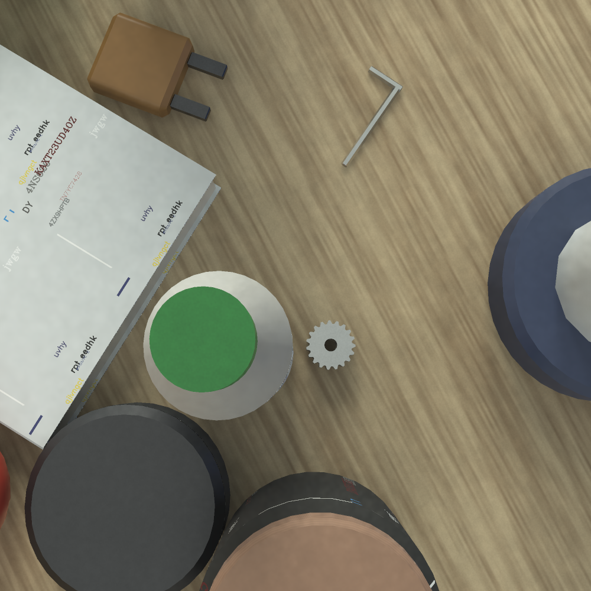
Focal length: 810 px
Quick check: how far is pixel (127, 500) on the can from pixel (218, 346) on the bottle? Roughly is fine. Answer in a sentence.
I get 14cm.
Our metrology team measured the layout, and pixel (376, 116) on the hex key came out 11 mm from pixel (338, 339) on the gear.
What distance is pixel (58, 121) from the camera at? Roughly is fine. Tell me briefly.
Close to 37cm.
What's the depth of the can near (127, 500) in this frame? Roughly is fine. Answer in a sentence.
It's 34cm away.
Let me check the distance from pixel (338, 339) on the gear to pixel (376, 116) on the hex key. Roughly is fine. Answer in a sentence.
That 11 mm doesn't fit this picture. I'd estimate 11cm.
